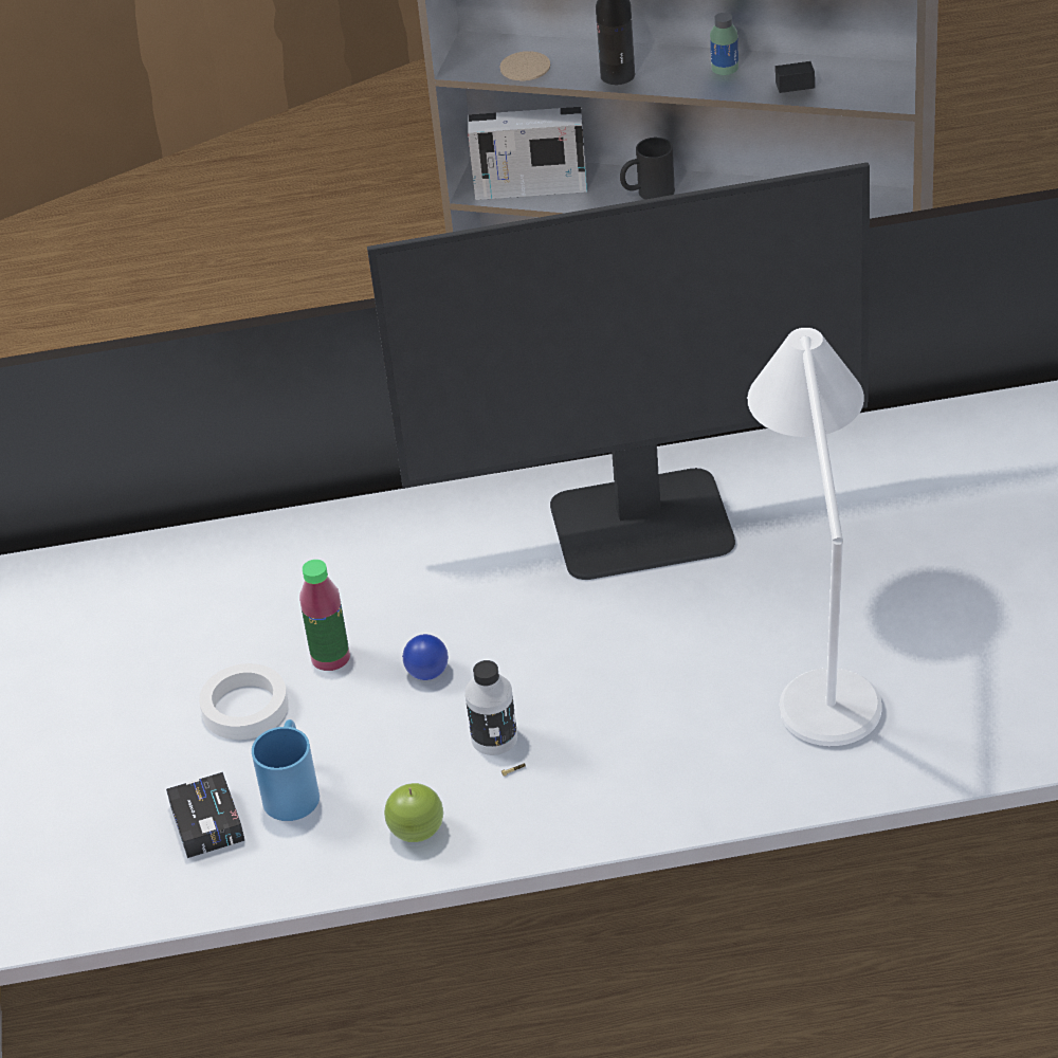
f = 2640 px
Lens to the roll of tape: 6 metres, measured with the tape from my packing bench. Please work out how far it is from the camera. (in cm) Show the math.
Distance from the camera = 600.0 cm, as given
Answer: 600.0 cm
